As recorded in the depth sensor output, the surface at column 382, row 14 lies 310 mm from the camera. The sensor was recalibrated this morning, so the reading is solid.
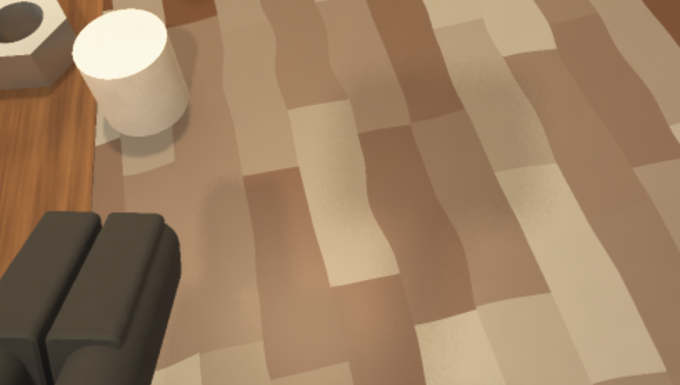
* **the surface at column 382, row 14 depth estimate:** 310 mm.
